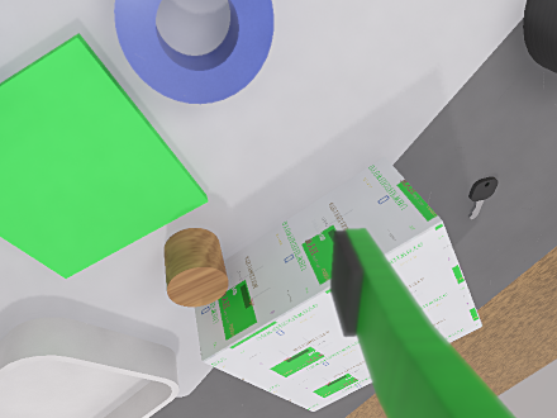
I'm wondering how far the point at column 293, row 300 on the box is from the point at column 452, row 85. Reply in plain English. They're about 15.3 centimetres apart.
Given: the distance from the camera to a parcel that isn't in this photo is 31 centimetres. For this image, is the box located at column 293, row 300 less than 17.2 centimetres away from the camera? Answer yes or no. No.
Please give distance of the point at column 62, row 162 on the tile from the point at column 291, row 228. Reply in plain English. approx 13.6 centimetres
